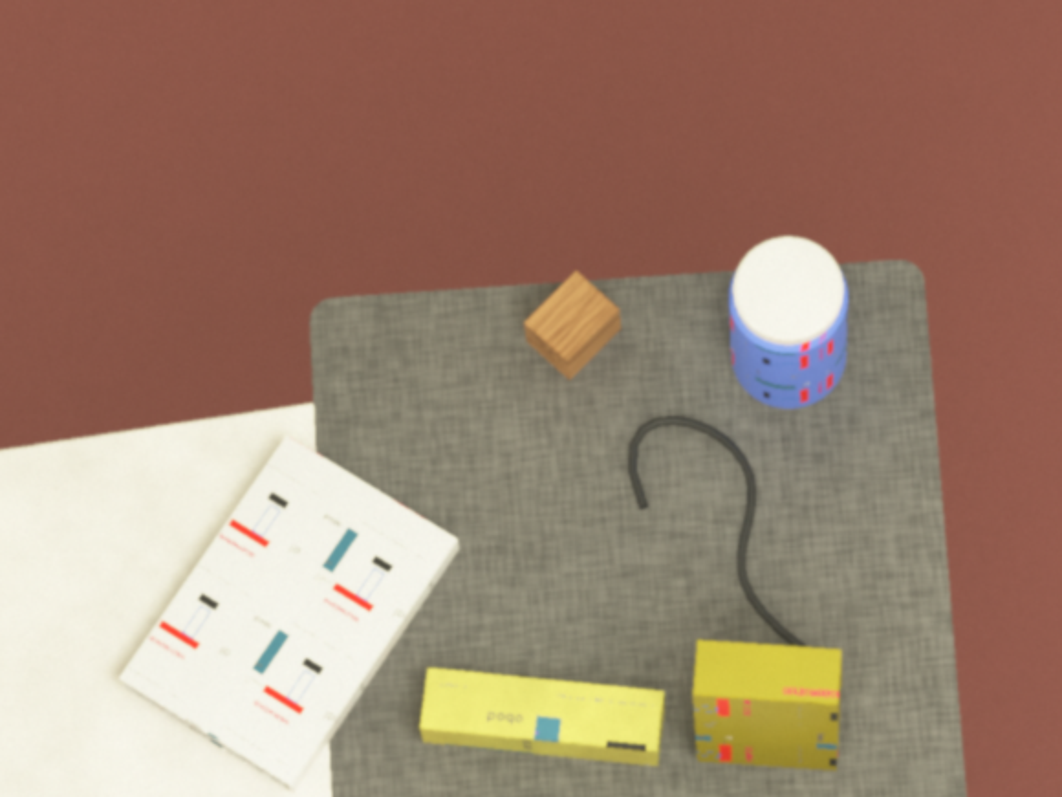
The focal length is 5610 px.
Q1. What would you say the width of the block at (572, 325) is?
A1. 0.2 ft, roughly.

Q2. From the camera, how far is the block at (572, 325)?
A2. The camera is 13.1 ft from the block at (572, 325).

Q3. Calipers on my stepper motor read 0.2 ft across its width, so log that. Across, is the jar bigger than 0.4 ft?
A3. no

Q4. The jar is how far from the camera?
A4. Estimated at 12.8 ft.

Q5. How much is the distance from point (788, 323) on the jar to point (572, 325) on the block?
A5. Around 0.6 ft, point to point.

